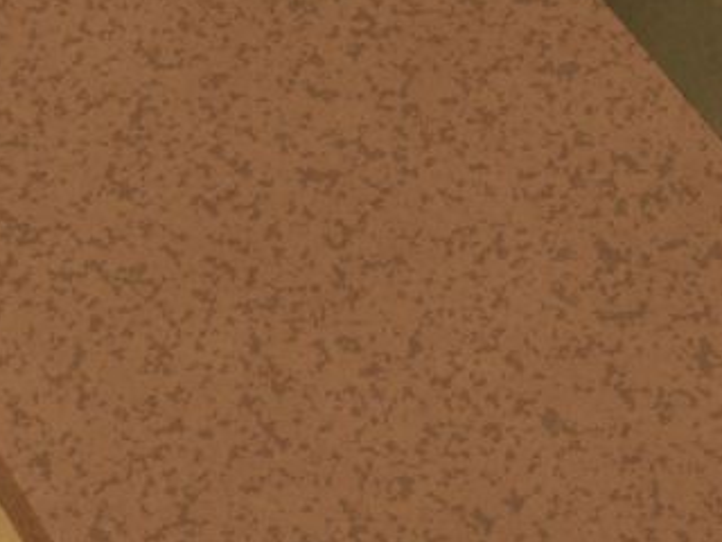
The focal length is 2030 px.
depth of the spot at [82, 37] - 32.9 cm
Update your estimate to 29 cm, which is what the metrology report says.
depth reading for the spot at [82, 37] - 29 cm
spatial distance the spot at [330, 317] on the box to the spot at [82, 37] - 5.7 cm
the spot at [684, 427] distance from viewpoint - 26 cm
